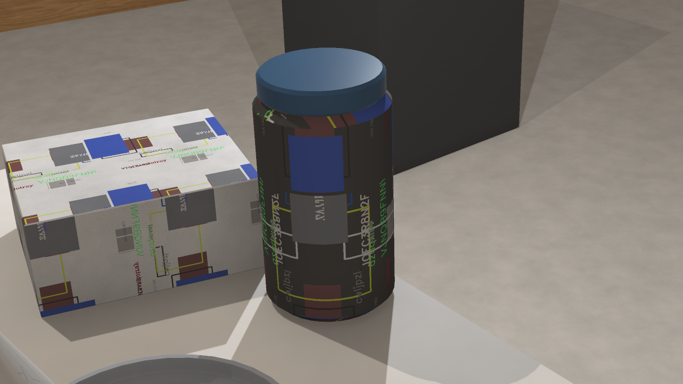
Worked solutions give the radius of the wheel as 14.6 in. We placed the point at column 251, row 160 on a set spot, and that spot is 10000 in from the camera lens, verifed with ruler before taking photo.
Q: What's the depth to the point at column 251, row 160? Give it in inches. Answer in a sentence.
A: About 95 in, going by the photo. Is 10000 in a typo?
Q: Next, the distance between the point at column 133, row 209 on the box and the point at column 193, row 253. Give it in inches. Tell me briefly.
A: 2.1 in
